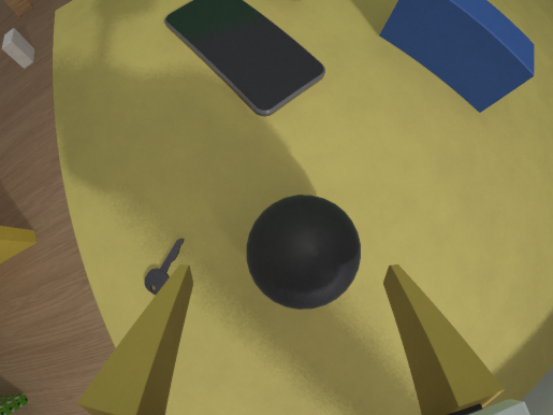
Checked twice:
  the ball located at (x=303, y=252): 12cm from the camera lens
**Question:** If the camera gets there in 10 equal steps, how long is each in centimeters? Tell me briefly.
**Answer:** Going by the figure you gave, it's 1.2cm.

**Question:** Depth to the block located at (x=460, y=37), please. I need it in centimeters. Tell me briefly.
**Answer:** 16cm.

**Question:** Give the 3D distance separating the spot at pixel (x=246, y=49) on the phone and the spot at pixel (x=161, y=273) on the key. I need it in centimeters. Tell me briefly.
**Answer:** 17.1cm

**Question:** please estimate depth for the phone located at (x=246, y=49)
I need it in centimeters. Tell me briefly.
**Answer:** The camera is 19.3cm from the phone located at (x=246, y=49).

